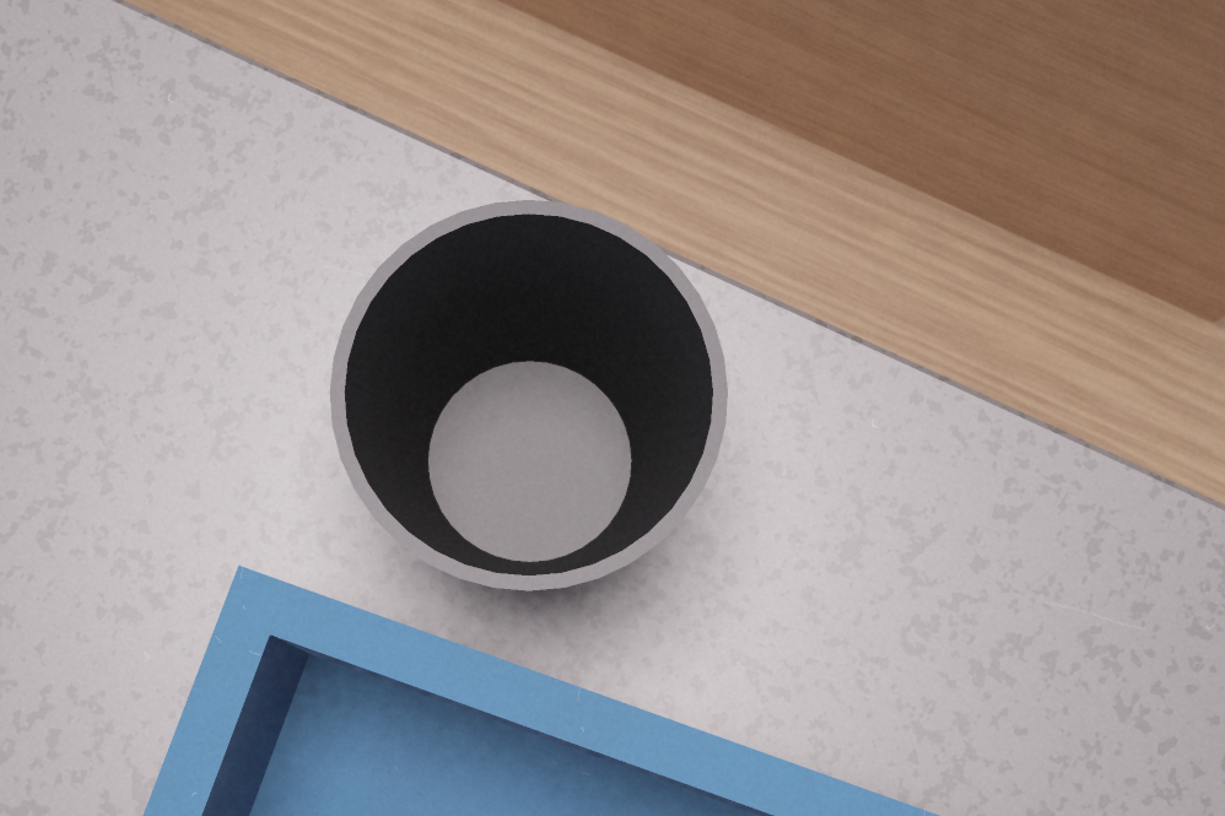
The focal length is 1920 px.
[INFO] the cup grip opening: 80 millimetres
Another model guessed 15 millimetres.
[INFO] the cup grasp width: 80 millimetres
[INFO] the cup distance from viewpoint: 481 millimetres
